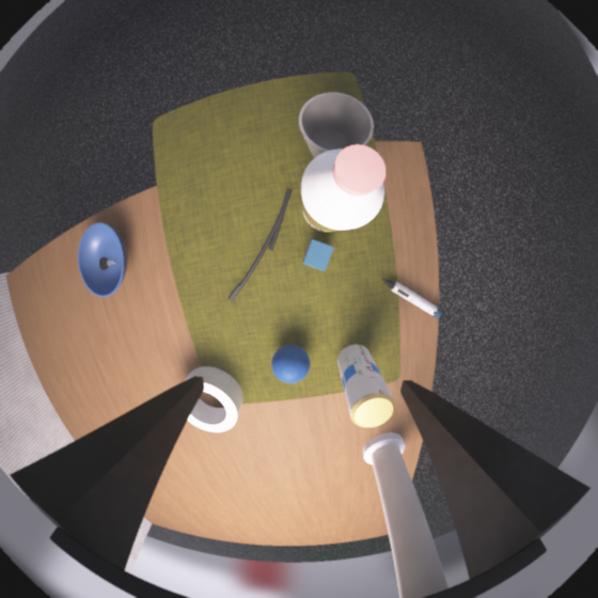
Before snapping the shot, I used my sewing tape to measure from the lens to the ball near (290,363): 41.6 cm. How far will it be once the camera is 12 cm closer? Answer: 29.6 cm
